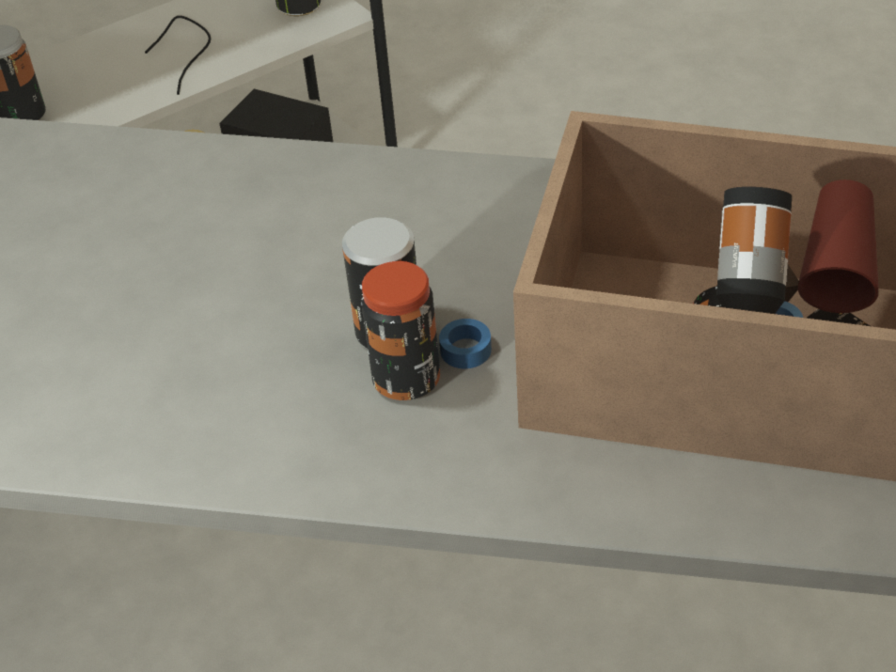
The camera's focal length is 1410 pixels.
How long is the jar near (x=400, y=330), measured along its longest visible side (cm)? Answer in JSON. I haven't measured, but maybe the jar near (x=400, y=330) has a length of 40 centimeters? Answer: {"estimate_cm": 13}
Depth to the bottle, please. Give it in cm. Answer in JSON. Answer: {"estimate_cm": 121}
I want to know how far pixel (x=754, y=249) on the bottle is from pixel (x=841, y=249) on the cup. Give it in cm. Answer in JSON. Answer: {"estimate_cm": 9}
